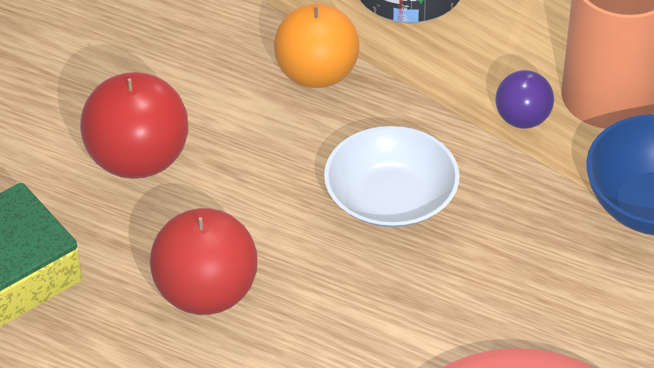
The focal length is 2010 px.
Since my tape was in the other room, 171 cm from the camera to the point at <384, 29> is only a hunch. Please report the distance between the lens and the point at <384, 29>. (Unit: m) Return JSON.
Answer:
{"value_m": 1.56}
